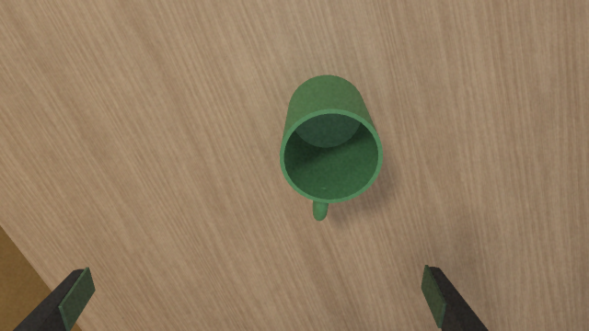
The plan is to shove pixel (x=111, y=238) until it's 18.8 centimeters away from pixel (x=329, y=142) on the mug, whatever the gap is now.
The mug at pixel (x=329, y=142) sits 36.1 centimeters from the camera.
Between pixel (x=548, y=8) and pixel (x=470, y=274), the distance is 26.7 centimeters.
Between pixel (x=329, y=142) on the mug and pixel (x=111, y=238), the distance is 25.7 centimeters.
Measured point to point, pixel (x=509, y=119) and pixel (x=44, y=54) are 41.2 centimeters apart.
